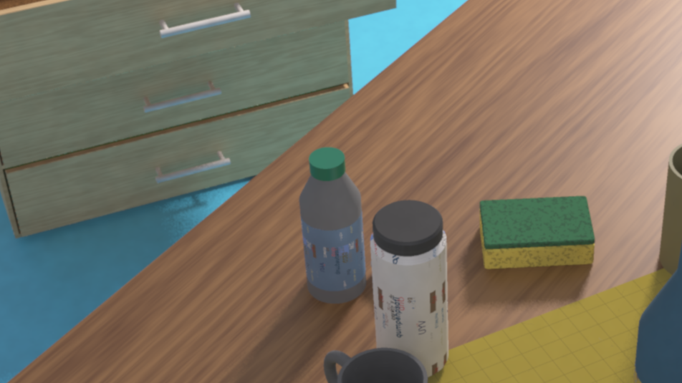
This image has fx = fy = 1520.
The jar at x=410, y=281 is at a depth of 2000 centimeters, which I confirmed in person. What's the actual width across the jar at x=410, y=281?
About 5.8 centimeters

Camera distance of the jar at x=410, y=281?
About 118.5 centimeters, going by the photo. Is 2000 centimeters a typo?

